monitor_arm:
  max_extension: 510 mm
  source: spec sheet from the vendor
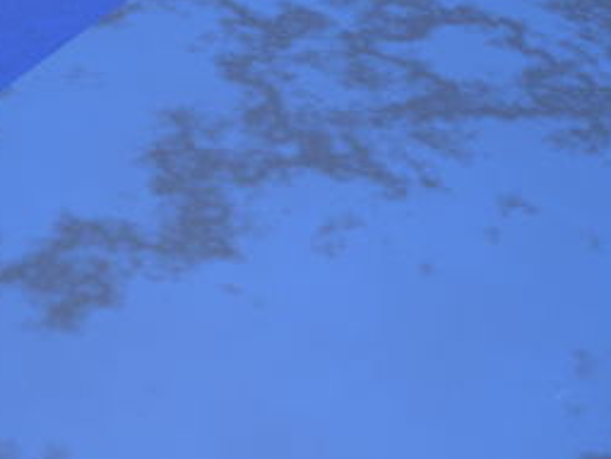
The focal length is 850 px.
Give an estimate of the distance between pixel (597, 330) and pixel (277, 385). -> The segment joining pixel (597, 330) and pixel (277, 385) has a length of 82 mm.
